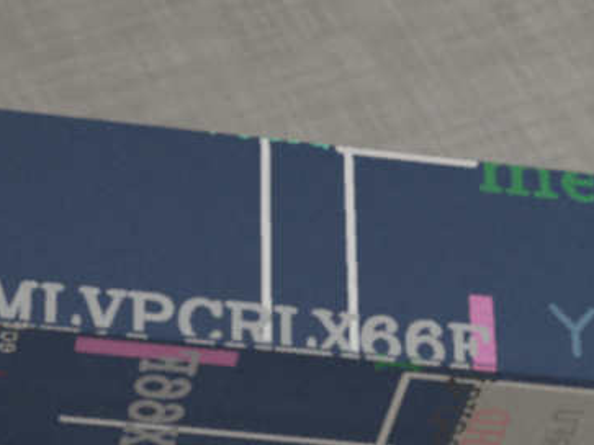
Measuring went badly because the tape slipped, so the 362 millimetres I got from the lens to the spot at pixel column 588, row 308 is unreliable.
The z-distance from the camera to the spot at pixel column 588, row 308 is 514 millimetres.
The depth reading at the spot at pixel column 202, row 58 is 585 millimetres.
